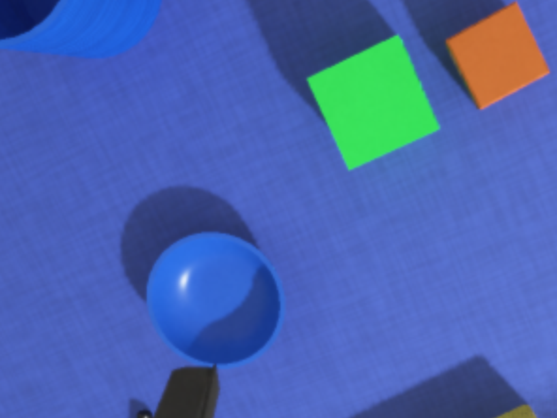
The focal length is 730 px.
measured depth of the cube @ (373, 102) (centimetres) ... 36.5
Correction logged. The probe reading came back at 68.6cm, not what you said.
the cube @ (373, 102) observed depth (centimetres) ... 68.6
